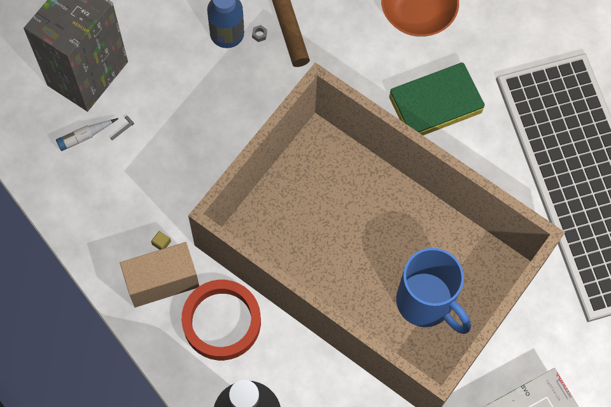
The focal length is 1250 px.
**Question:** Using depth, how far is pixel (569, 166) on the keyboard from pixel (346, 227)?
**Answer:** About 31 cm.

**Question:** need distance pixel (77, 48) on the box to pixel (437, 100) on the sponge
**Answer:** About 48 cm.

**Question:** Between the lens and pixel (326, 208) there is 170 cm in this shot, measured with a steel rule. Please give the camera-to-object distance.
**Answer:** 170 cm.

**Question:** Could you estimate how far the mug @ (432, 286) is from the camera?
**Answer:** About 166 cm.

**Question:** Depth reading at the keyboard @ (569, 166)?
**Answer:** About 171 cm.

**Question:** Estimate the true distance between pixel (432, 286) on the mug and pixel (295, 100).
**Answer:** About 31 cm.

